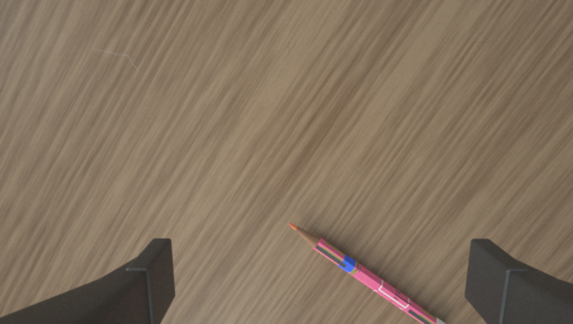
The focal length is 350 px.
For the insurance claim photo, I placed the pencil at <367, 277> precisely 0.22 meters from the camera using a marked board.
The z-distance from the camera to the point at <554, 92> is 0.204 meters.
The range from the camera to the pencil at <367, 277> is 0.22 meters.
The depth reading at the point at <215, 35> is 0.2 meters.
